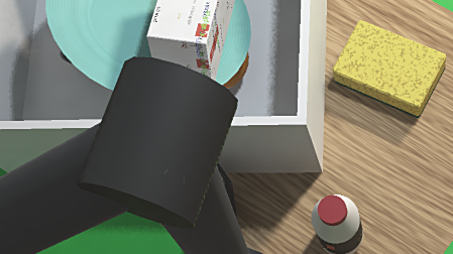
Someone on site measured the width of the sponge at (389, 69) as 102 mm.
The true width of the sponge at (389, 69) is 102 mm.
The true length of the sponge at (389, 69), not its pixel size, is 148 mm.
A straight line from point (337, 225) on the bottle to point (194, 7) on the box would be 345 mm long.
